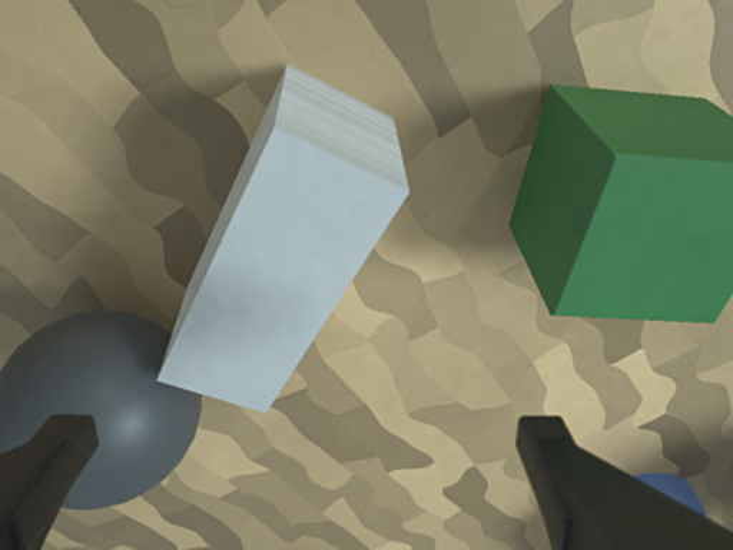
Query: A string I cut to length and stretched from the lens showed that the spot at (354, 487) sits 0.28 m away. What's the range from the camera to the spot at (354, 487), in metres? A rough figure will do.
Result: 0.28 m
